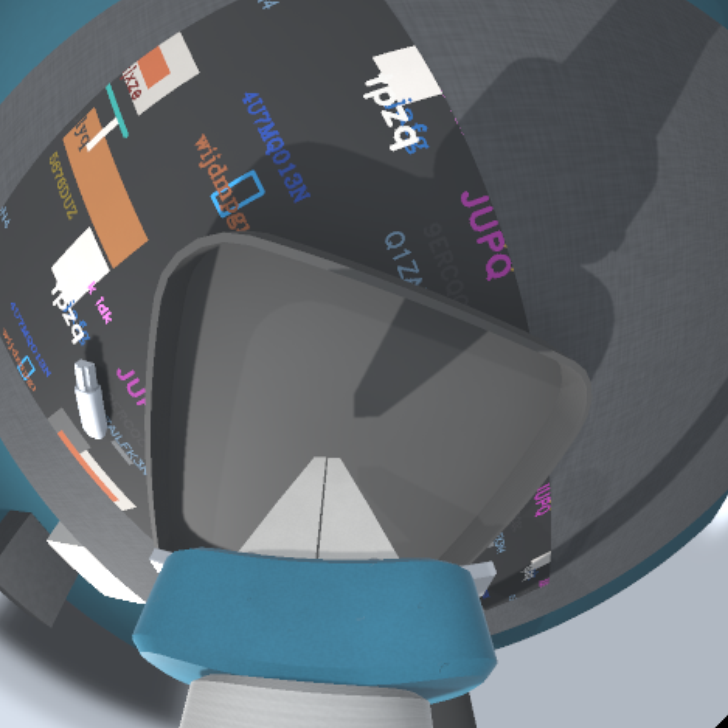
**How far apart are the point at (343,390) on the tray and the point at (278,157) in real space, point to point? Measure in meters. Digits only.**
0.109

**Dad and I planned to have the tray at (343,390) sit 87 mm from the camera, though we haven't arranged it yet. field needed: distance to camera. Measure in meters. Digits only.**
0.155

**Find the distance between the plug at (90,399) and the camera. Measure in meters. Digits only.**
0.139

